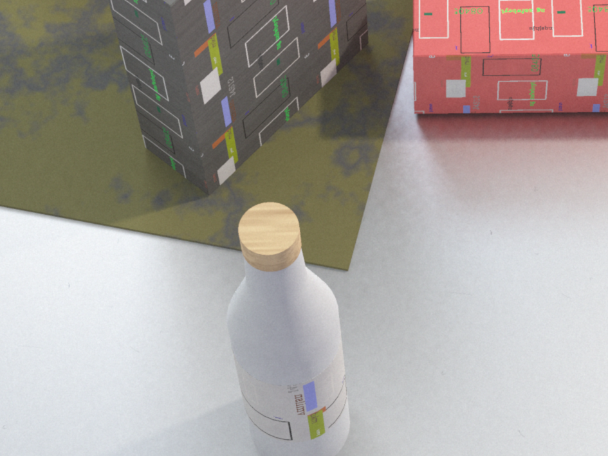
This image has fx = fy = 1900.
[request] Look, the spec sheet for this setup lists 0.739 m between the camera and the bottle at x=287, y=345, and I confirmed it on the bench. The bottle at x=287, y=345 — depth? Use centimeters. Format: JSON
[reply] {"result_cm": 73.9}
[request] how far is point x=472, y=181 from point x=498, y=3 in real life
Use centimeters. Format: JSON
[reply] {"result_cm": 8.4}
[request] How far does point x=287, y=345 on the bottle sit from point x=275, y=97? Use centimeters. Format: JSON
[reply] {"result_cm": 19.4}
